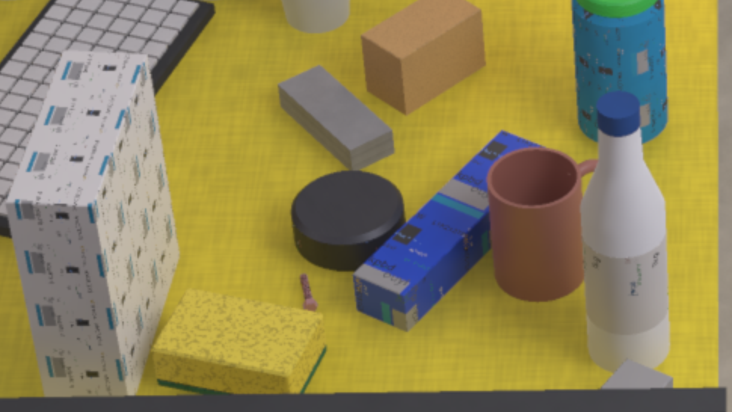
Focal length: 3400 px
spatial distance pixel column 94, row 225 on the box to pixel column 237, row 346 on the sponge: 0.16 metres
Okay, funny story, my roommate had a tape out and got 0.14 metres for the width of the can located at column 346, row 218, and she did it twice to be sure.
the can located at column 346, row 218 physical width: 0.14 metres
